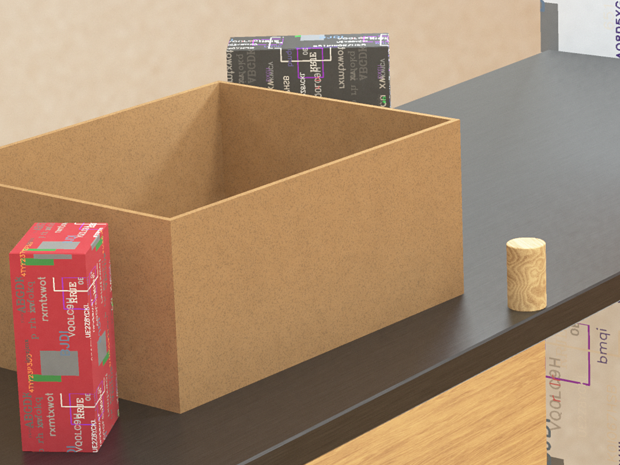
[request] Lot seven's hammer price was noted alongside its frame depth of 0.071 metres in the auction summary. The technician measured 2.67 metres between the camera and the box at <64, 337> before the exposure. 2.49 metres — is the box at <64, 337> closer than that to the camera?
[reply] no
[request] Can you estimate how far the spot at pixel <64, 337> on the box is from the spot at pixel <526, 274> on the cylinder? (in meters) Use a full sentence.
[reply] As the crow flies, the spot at pixel <526, 274> on the cylinder to the spot at pixel <64, 337> on the box is 0.59 metres.
